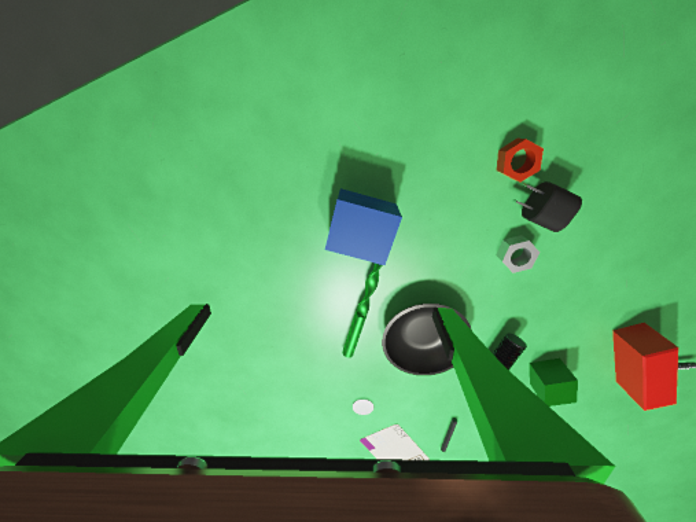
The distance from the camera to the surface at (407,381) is 332 mm.
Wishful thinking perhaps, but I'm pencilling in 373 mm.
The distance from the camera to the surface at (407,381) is 332 mm.
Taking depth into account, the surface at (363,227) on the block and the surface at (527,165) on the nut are 131 mm apart.
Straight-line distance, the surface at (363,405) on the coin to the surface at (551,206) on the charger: 269 mm.
